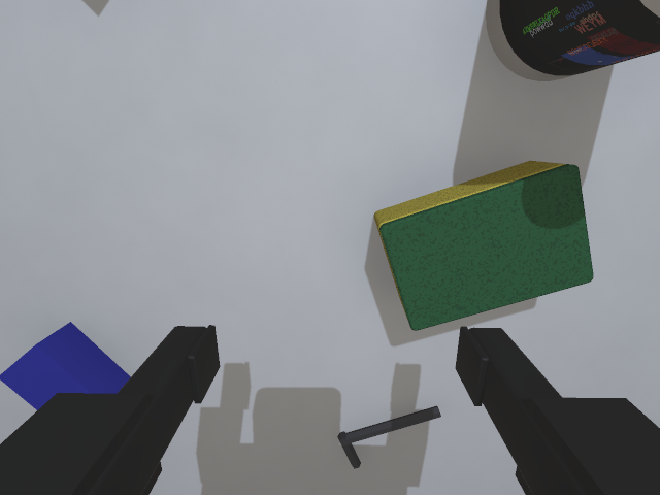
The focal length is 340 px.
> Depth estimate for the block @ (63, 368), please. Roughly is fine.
20cm
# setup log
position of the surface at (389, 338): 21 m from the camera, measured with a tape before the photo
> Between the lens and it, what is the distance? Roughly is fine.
About 21cm, going by the photo. Is 21 m a typo?
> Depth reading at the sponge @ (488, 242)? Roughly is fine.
16cm
